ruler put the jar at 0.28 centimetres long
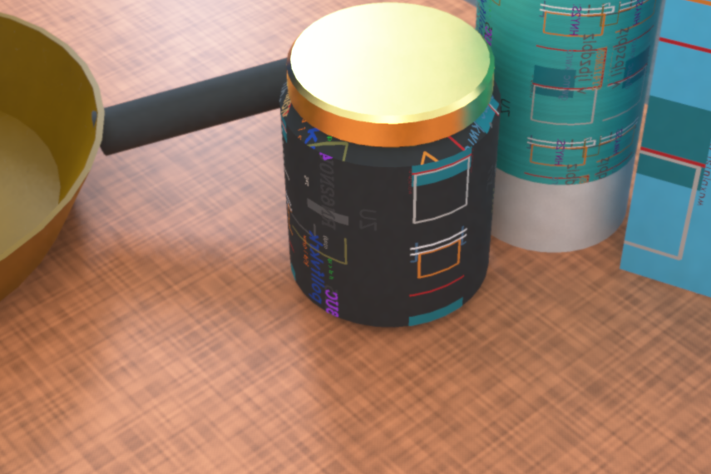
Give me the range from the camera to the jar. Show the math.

0.28 centimetres can't be right, so I'll go by the picture.
Real size ~ 13.4 cm
Opposite edges: (390, 3), (390, 327)
Size in the image = 327 - 3 = 324 px
Focal length ~ 1270 px
Depth = focal length * real size / size in the image = 1270 * 13.4 / 324 = 52.5 cm
